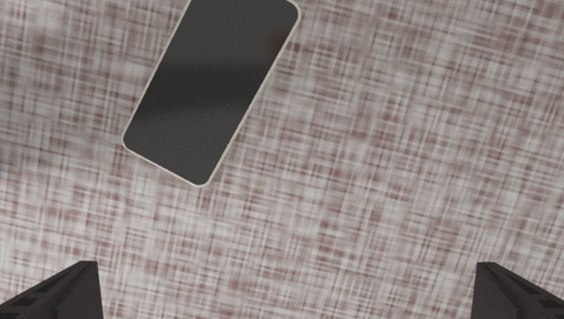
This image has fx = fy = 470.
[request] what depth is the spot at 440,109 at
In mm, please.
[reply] 326mm
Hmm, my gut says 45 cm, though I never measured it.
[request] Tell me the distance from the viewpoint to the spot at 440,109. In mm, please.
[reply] 326mm
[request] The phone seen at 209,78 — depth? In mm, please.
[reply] 314mm
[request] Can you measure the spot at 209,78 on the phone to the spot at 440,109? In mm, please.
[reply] 161mm
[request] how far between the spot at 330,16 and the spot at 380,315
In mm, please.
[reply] 228mm
